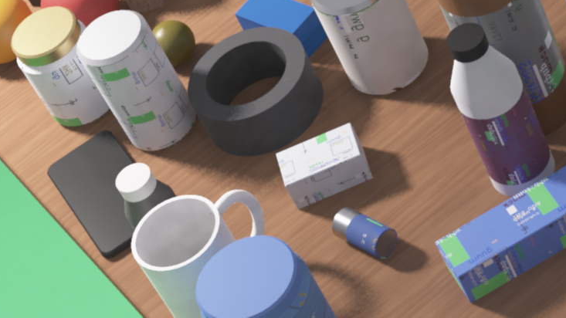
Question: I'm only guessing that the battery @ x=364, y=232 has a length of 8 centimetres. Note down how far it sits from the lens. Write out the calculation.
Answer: Actual size ≈ 5.5 cm
Edge pixels: (334, 217), (394, 247)
Apparent size = sqrt((394 - 334)^2 + (247 - 217)^2) = 67 px
Focal length ≈ 2000 px
Depth = focal length * actual size / apparent size = 2000 * 5.5 / 67 = 164.2 cm
